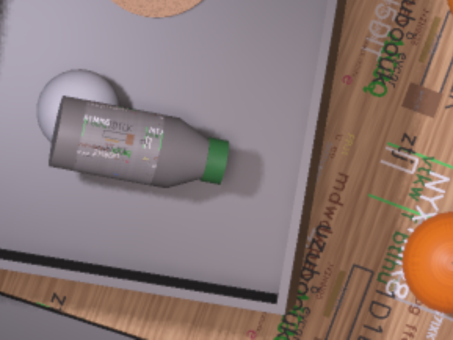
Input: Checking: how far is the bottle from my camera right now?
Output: Around 210 cm
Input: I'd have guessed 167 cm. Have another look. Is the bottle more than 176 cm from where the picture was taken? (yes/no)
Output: Yes
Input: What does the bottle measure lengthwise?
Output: Around 12 cm
